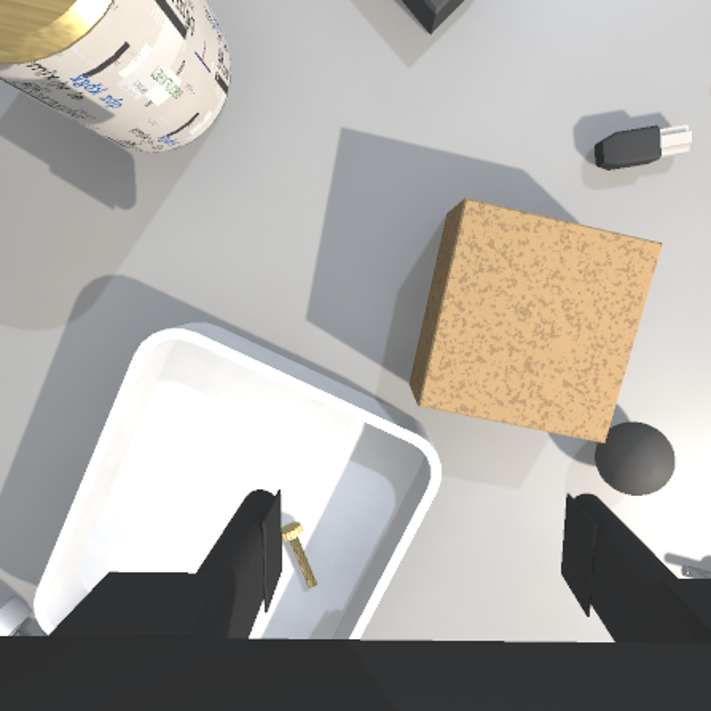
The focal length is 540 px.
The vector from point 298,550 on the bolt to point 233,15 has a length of 25 cm.
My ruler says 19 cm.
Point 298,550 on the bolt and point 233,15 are 19 cm apart.
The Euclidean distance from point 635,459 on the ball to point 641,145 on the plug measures 11 cm.
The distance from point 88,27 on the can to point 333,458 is 15 cm.
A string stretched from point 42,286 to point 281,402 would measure 9 cm.
